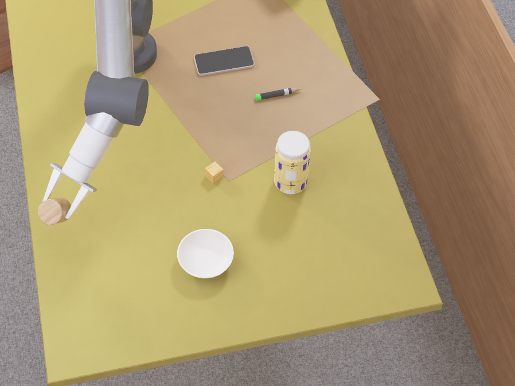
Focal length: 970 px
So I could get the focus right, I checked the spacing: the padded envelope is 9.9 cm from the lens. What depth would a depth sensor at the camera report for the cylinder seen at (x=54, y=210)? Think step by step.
Real size ~ 6.5 cm
Edge pixels: (38, 214), (69, 208)
Size in the image = sqrt((69 - 38)**2 + (214 - 208)**2) = 32 px
Distance = focal length * real size / size in the image = 970 * 6.5 / 32 = 197.0 cm
